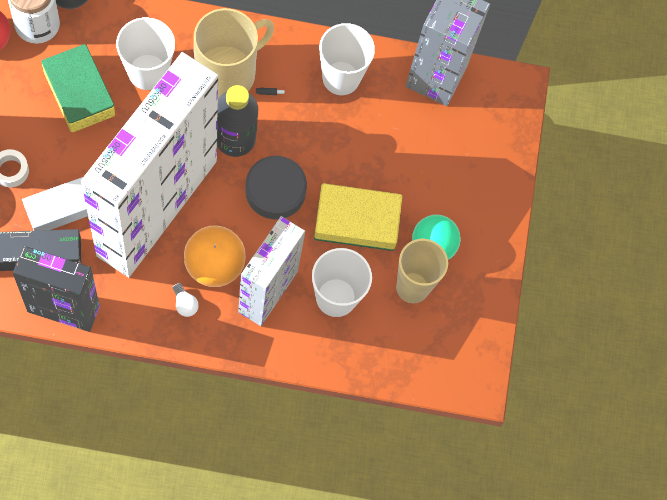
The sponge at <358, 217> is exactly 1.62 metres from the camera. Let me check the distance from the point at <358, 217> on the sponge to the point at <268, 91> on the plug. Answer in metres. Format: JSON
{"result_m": 0.18}
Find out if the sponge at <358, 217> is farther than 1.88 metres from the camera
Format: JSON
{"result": false}
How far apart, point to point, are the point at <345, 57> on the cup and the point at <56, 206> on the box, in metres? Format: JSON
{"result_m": 0.36}
